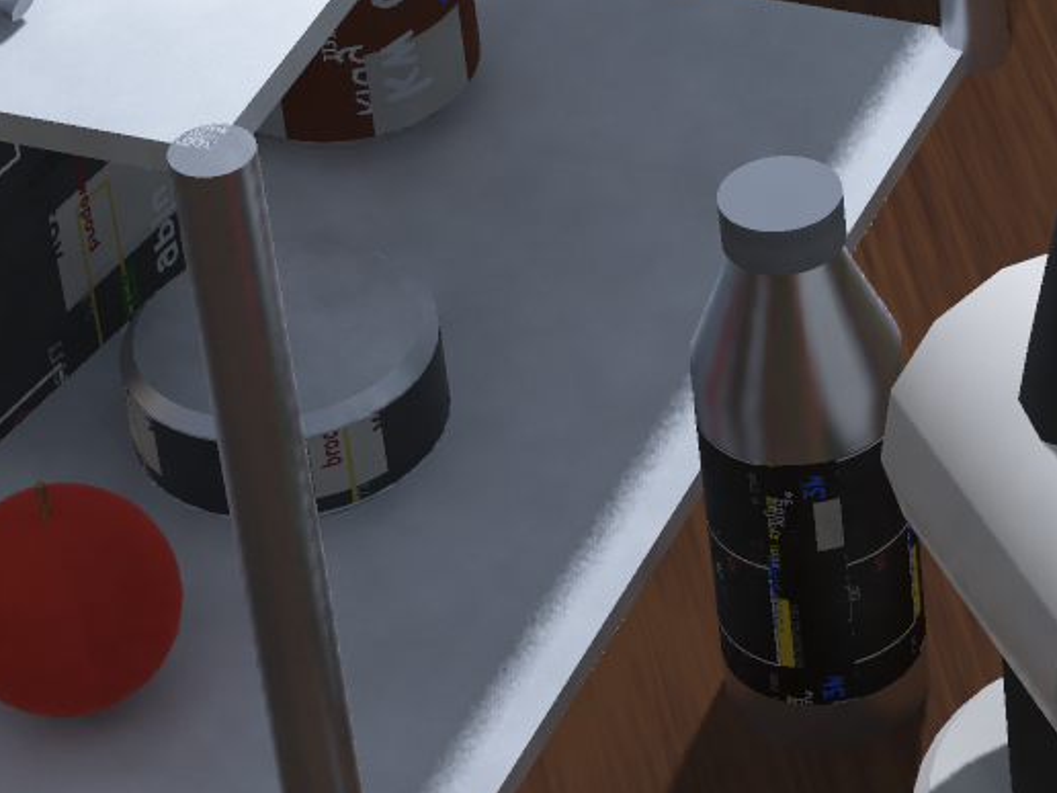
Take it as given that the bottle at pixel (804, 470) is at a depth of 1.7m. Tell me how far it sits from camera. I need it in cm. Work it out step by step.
Depth ≈ 170.0 cm, as given
So the depth is 170.0 cm.
